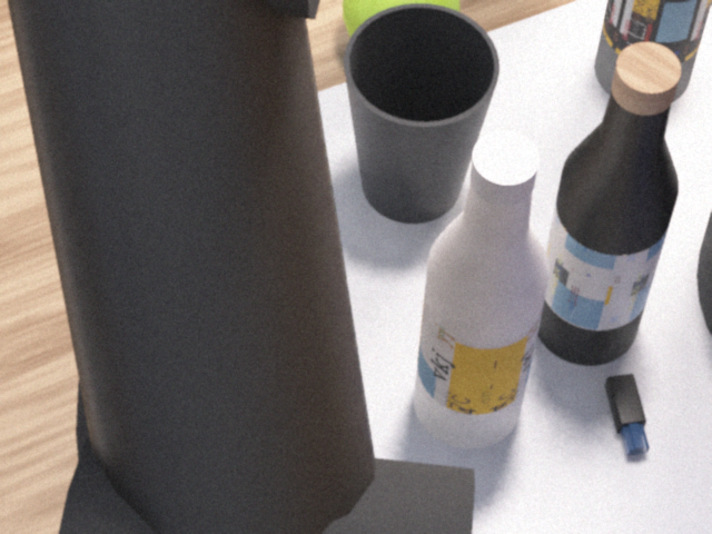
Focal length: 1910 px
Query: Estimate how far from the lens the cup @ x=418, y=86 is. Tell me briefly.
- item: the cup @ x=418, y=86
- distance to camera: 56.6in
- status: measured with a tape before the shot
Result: 56.6in, as you mentioned.
